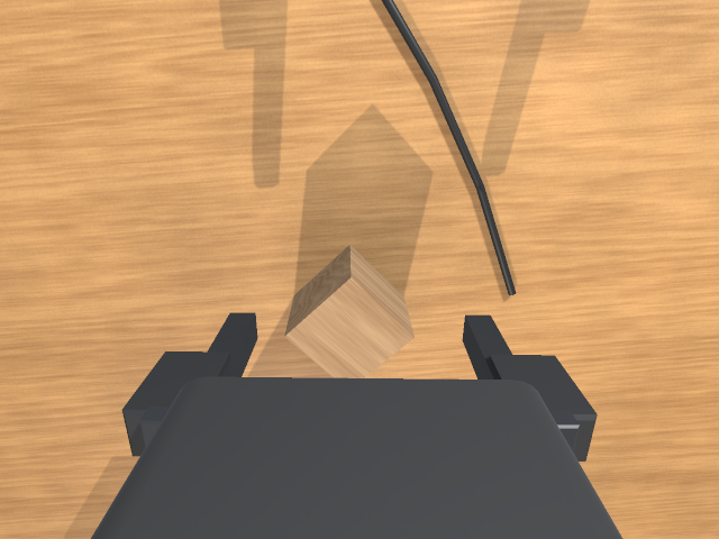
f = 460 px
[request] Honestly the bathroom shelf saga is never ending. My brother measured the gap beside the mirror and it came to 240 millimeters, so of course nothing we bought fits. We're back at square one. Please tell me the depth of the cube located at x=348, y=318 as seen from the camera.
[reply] ~162 millimeters
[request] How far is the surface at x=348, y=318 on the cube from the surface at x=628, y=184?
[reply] ~122 millimeters
